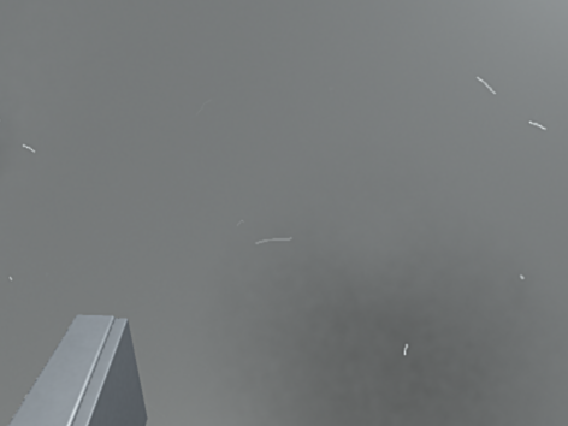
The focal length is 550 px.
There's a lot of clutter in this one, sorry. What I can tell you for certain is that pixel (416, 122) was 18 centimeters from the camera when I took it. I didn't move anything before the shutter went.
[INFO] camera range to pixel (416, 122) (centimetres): 18
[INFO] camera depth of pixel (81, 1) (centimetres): 20
